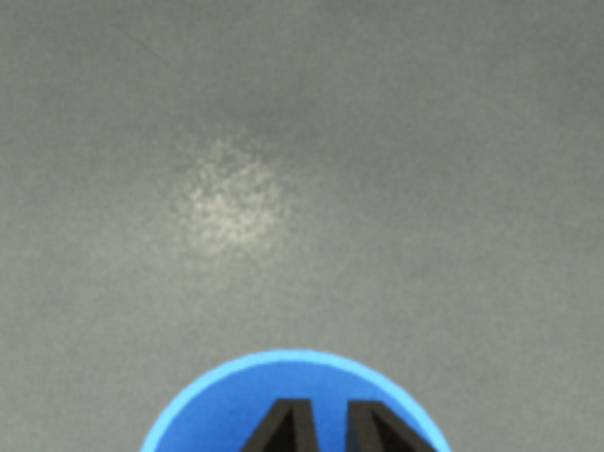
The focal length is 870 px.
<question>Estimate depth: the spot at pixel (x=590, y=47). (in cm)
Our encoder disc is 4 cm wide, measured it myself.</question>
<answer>43.9 centimetres.</answer>
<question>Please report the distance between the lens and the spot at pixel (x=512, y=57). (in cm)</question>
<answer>43.2 centimetres.</answer>
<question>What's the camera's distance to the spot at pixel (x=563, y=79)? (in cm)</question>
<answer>42.6 centimetres.</answer>
